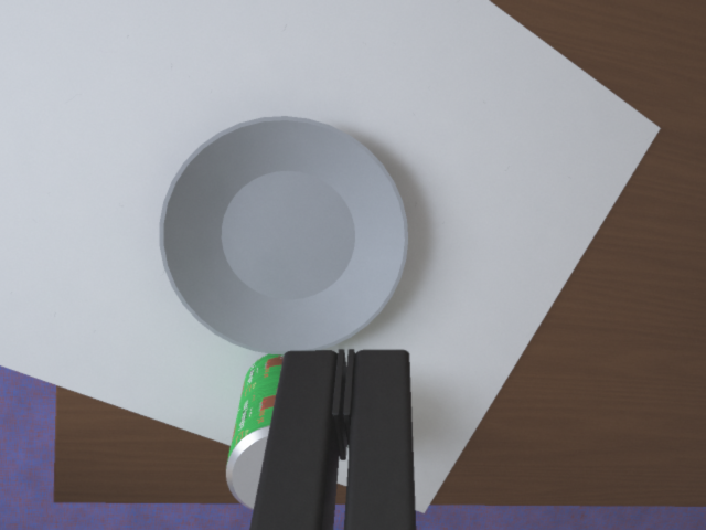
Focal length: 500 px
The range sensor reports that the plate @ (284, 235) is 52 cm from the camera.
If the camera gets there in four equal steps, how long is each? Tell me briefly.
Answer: That would be 13 cm.
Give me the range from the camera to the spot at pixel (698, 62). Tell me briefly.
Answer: 52.9 cm.
